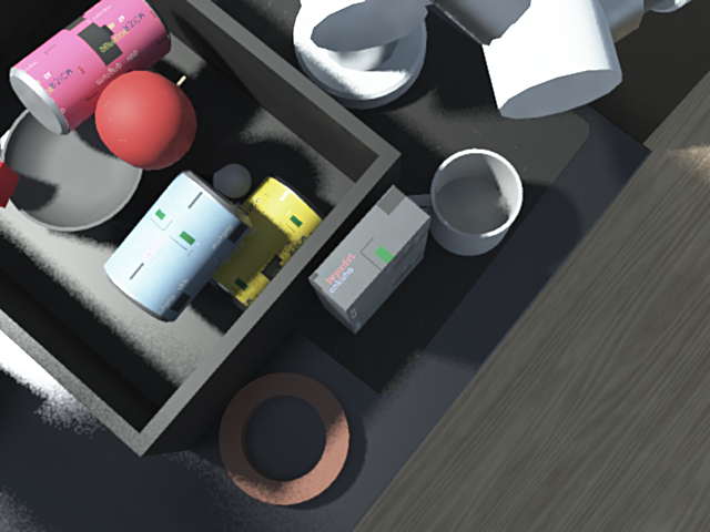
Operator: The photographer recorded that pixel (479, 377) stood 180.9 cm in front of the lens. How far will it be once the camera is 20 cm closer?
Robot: That would be 160.9 cm.
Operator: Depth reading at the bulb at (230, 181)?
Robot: Measured from the camera, the bulb at (230, 181) is 88.2 cm away.
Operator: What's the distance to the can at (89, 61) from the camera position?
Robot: The can at (89, 61) sits 76.2 cm from the camera.
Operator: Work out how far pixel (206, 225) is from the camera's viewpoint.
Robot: The depth of pixel (206, 225) is 76.7 cm.
